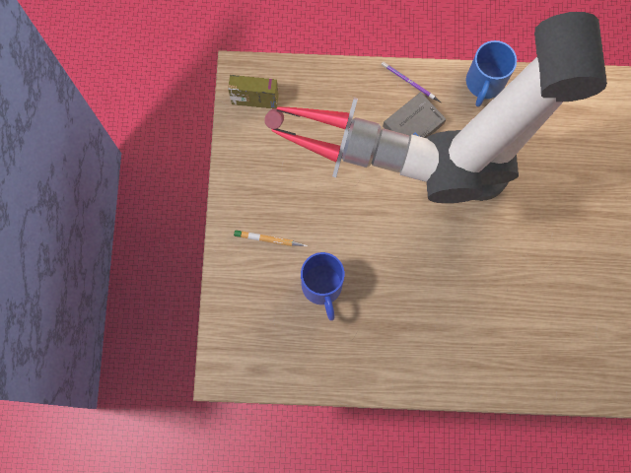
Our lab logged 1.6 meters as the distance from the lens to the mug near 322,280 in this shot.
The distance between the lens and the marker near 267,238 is 1.61 meters.
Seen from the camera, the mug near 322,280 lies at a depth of 1.6 meters.
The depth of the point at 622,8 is 2.54 meters.
